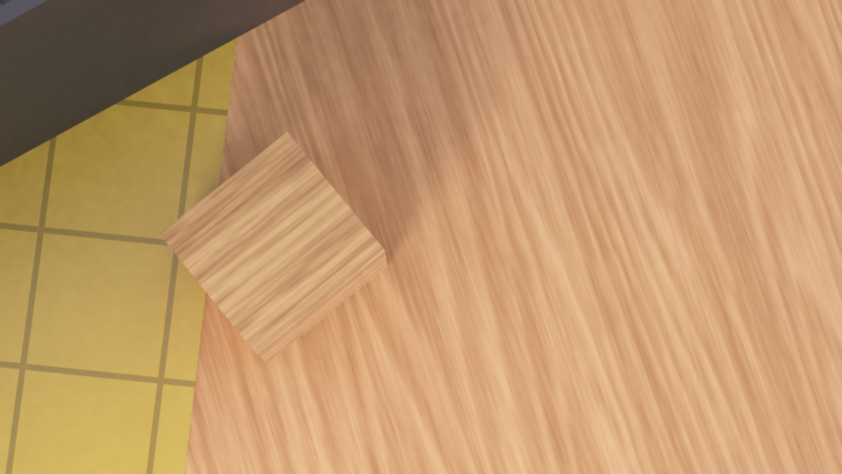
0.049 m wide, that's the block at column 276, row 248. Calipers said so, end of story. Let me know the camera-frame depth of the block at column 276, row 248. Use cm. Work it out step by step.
Physical size ≈ 4.9 cm, as given
Edge pixels: (212, 299), (339, 196)
Size in the image = √((339 − 212)² + (299 − 196)²) = 164 px
Focal length ≈ 1770 px
Depth = focal length × physical size ÷ size in the image = 1770 × 4.9 ÷ 164 = 52.9 cm
